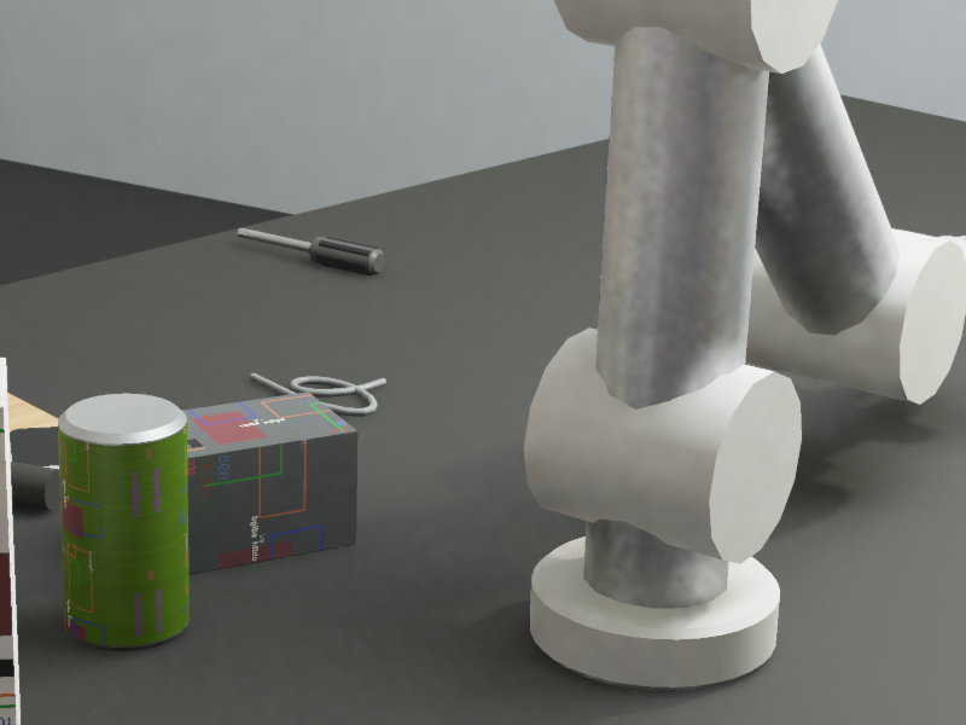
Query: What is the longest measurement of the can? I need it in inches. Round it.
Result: approximately 5 inches
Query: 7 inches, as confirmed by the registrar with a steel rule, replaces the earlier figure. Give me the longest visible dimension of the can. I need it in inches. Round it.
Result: 7 inches
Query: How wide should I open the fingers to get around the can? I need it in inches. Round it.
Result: approximately 3 inches
